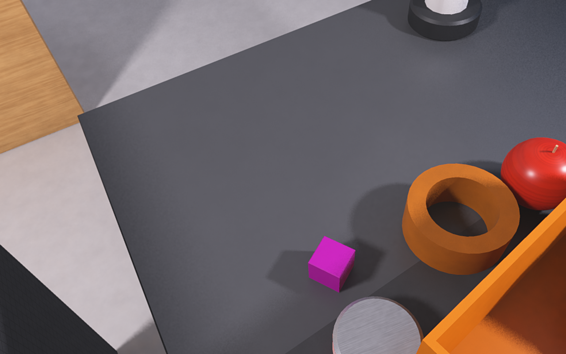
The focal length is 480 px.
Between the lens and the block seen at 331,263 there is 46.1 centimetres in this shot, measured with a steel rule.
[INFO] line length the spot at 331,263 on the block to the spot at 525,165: 21.6 centimetres.
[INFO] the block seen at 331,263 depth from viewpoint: 46.1 centimetres.
